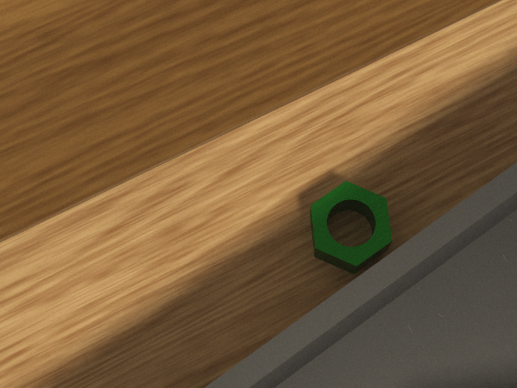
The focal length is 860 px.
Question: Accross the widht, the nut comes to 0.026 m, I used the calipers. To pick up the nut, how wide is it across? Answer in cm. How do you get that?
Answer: True size = 2.6 cm (given)
There's nothing to calculate: the width is 2.6 cm.
